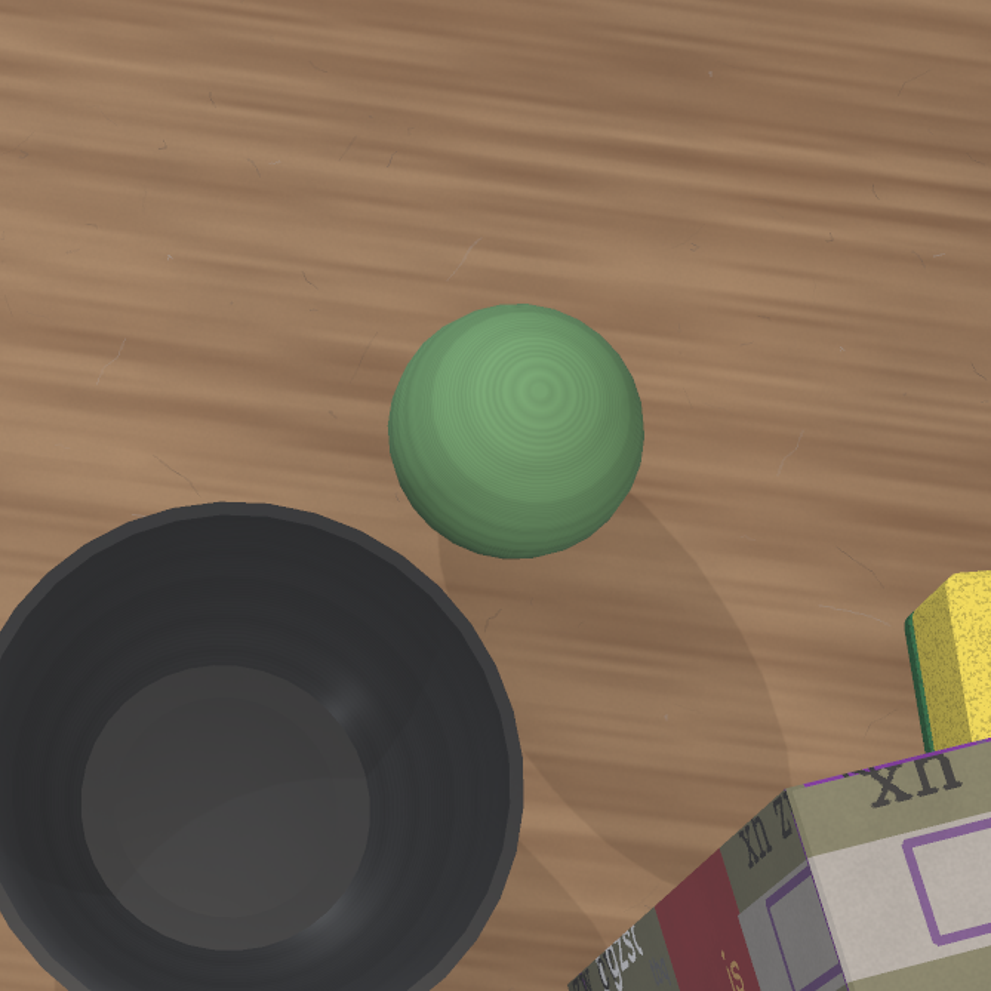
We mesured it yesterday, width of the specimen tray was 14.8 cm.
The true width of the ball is 5.6 cm.
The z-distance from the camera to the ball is 89 cm.
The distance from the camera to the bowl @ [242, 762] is 91.4 cm.
